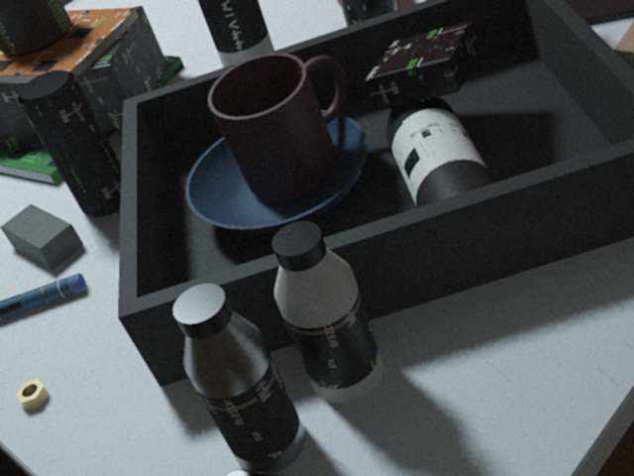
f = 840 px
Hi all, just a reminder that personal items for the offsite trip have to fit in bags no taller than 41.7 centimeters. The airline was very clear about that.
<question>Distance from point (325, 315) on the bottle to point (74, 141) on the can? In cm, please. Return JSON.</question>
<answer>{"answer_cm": 34.5}</answer>
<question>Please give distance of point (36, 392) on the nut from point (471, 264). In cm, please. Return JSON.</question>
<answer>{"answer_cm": 33.3}</answer>
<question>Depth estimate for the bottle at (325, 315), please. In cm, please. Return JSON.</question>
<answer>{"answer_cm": 50.1}</answer>
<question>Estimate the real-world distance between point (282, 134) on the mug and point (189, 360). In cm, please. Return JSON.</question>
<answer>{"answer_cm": 24.7}</answer>
